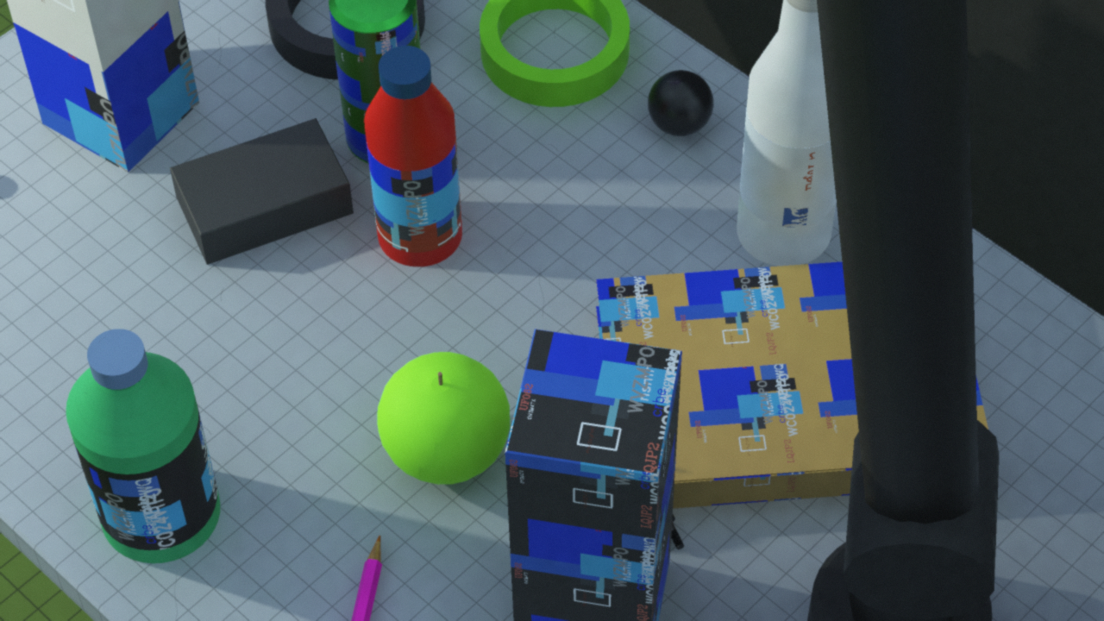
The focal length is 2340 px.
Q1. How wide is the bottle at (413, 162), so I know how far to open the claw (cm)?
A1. about 5 cm

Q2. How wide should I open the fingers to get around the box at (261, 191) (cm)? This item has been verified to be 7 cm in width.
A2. 7 cm

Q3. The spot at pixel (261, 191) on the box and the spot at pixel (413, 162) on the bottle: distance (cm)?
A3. about 13 cm

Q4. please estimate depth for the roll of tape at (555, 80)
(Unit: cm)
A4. about 160 cm

